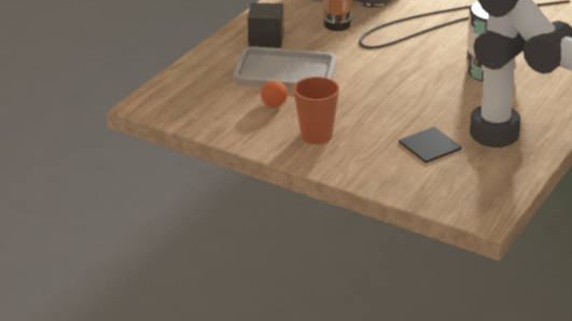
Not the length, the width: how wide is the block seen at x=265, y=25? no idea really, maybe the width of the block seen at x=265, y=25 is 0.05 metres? Roughly 0.06 metres
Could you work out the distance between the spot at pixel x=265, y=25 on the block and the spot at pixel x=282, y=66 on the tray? Roughly 0.08 metres
